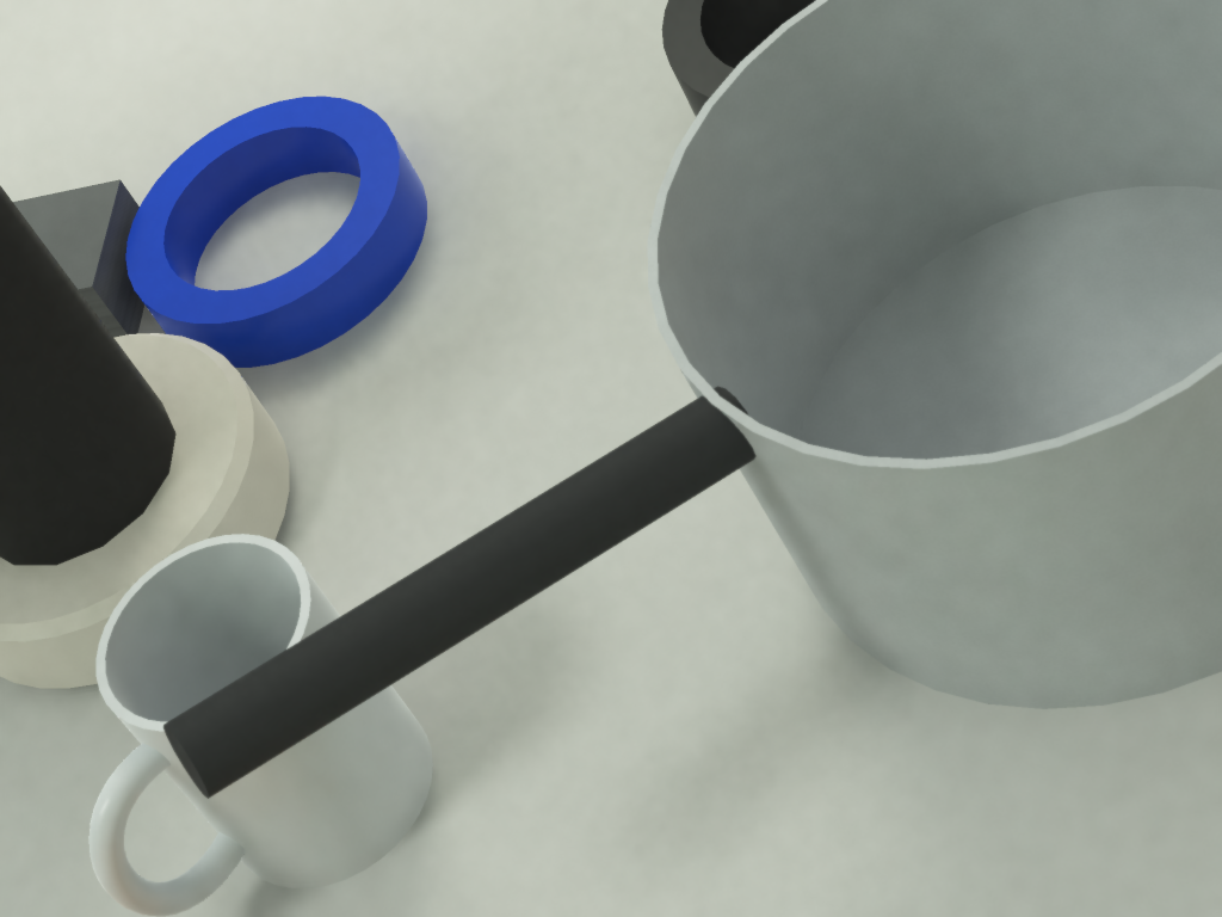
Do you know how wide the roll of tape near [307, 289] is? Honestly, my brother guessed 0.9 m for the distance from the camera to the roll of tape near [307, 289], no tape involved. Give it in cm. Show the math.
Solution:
Distance from the camera ≈ 107.3 cm
Opposite edges: (149, 309), (406, 155)
Size in pixels = √((406 - 149)² + (309 - 155)²) = 300 px
Focal length ≈ 3100 px
True size = distance from the camera × size in pixels / focal length = 107.3 × 300 / 3100 = 10.4 cm
